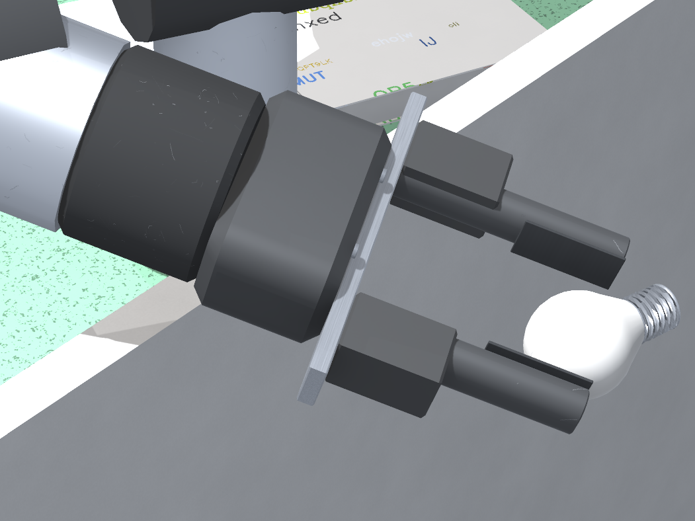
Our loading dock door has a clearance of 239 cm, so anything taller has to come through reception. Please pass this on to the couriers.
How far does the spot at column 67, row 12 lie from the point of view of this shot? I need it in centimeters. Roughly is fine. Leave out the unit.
122
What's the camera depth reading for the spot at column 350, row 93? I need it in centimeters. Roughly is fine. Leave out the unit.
116
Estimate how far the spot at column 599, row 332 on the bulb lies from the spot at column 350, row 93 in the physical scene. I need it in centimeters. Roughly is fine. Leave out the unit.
46
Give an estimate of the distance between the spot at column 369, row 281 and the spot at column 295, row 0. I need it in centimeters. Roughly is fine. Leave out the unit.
19
